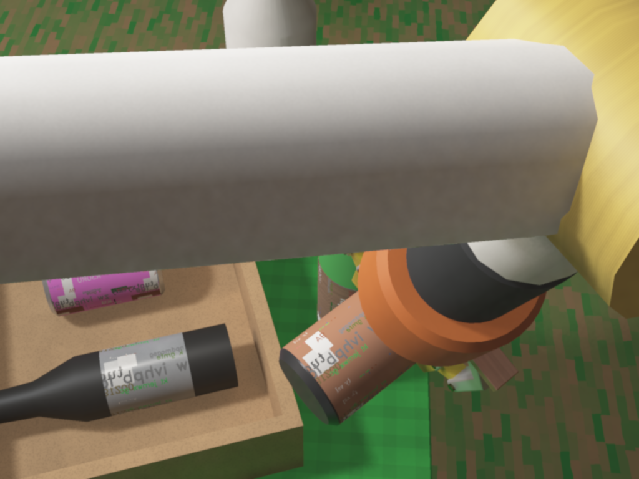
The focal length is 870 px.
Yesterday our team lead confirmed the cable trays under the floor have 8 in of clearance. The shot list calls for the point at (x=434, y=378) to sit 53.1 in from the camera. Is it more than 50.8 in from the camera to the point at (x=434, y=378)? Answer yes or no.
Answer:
Yes
